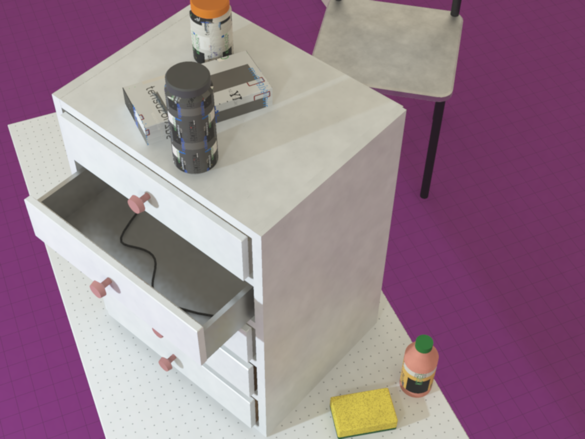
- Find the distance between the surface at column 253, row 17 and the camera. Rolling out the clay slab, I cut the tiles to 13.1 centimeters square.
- around 368.5 centimeters
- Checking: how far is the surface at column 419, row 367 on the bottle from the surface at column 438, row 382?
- around 107.3 centimeters
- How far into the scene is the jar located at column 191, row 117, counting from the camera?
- around 116.3 centimeters
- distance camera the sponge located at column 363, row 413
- around 159.5 centimeters
